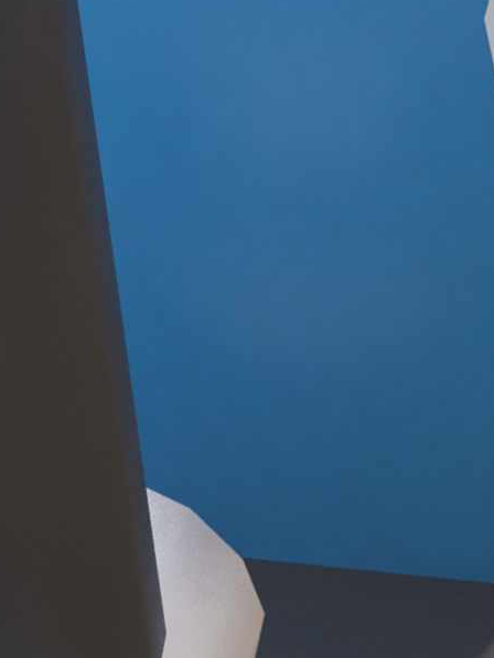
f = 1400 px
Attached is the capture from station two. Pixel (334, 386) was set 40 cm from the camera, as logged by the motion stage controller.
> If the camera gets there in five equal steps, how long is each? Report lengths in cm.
8
